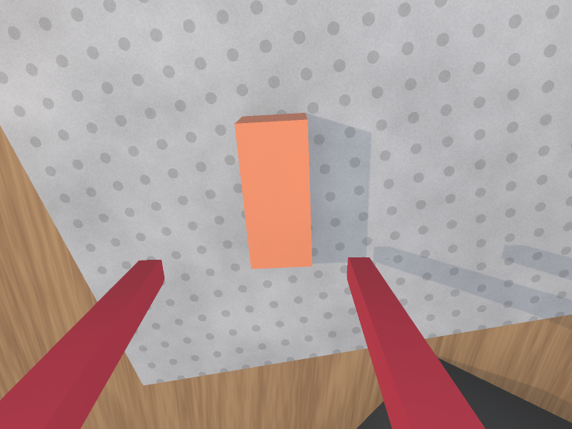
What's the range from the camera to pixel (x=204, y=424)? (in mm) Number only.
235
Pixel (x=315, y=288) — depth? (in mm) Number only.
189
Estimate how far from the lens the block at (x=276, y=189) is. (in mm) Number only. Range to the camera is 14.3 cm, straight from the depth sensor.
143
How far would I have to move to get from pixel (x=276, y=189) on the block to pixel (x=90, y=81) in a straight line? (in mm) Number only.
94
